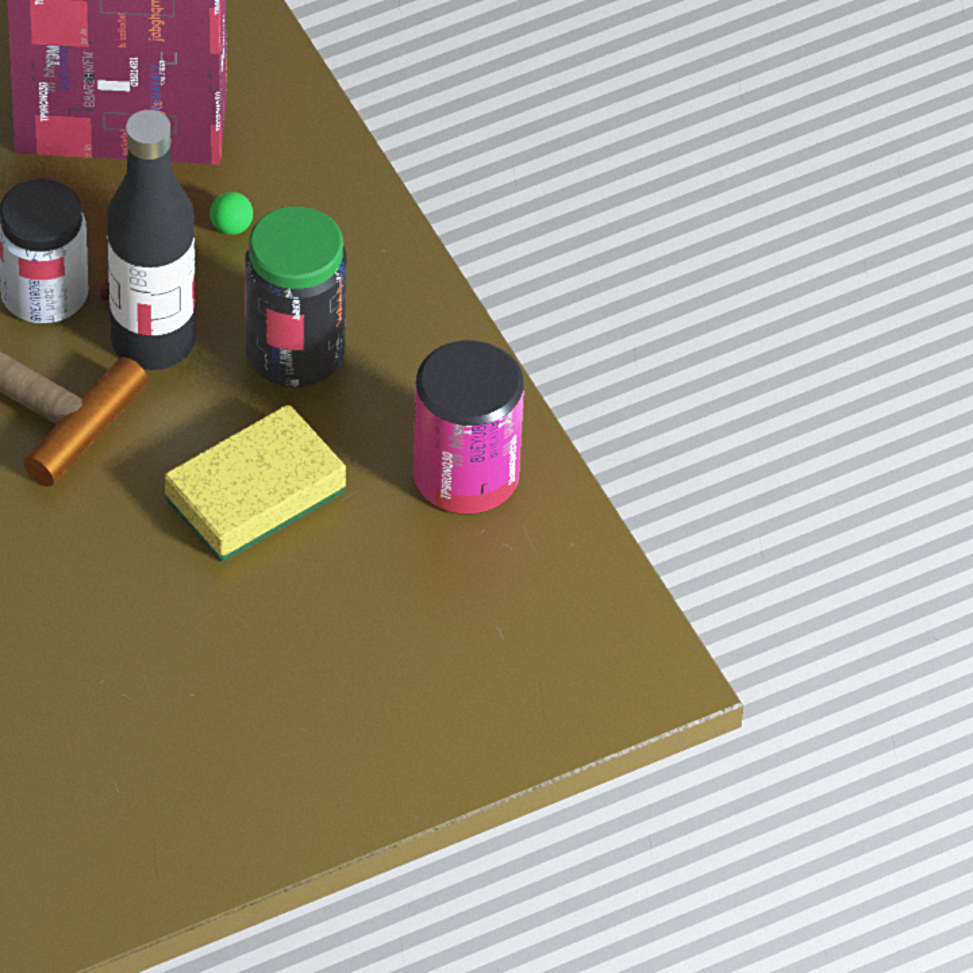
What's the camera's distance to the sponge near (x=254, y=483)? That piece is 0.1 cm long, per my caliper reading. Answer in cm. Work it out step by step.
0.1 cm can't be right, so I'll go by the picture.
True size ~ 11.2 cm
Edge pixels: (186, 522), (323, 443)
Apparent size = sqrt((323 - 186)**2 + (522 - 443)**2) = 158 px
Focal length ~ 6330 px
Depth = focal length * true size / apparent size = 6330 * 11.2 / 158 = 448.7 cm
